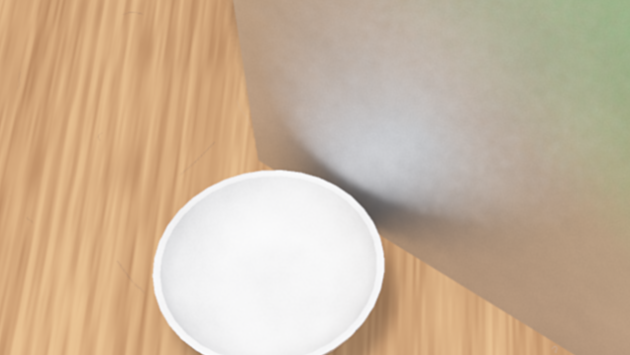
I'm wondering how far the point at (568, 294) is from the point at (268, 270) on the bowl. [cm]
Around 14.5 centimeters

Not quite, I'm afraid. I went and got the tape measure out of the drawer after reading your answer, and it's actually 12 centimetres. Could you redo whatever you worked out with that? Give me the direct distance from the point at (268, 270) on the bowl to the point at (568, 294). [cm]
12 centimeters

